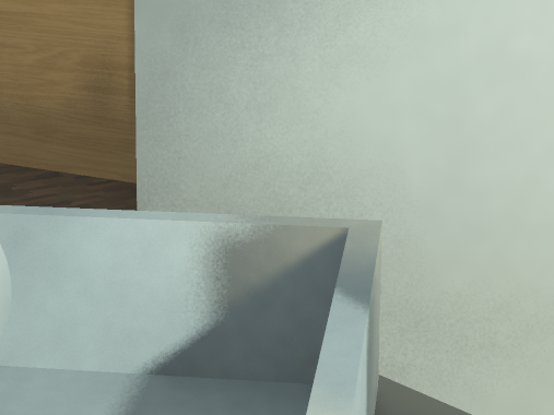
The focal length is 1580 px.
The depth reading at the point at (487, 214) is 77.8 centimeters.
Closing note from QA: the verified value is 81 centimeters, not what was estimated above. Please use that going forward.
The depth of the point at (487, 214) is 81 centimeters.
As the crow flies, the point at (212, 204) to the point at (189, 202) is 2.5 centimeters.
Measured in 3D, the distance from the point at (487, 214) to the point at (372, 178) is 8.5 centimeters.
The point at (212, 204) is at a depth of 99.4 centimeters.
